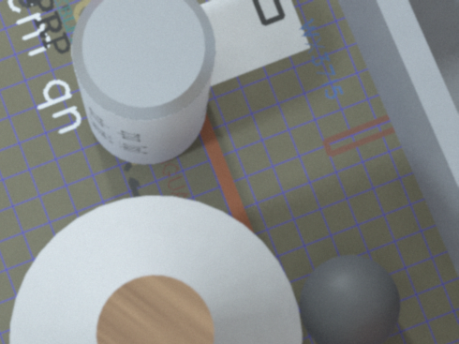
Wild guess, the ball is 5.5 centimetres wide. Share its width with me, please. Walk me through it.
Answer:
Depth: about 70.2 cm
Edge pixels: (314, 340), (385, 270)
Size in pixels = sqrt((385 - 314)^2 + (340 - 270)^2) = 100 px
Focal length: about 1660 px
Actual size = depth * size in pixels / focal length = 70.2 * 100 / 1660 = 4.2 cm
